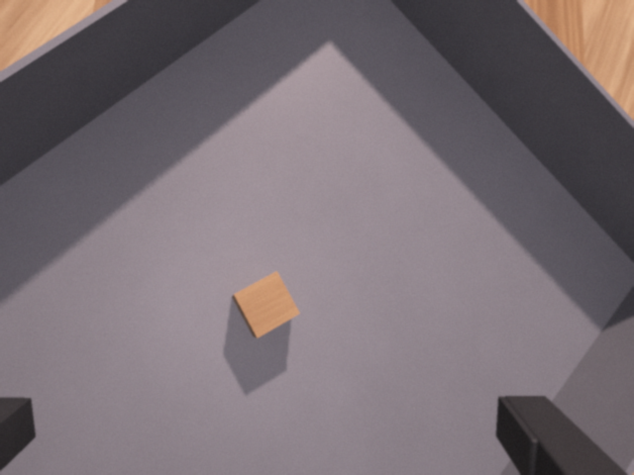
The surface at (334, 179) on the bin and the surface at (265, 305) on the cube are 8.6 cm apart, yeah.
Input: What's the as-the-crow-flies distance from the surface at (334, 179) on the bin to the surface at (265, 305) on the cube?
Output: No need to estimate: it's 8.6 cm.
